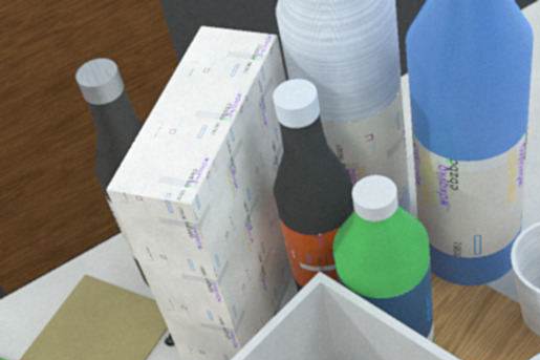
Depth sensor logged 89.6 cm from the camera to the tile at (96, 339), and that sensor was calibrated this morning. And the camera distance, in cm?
89.6 cm
